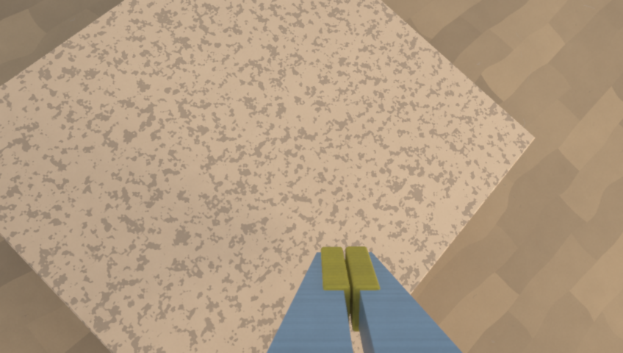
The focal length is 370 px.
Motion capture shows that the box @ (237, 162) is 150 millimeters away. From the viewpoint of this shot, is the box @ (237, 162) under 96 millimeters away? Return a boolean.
false
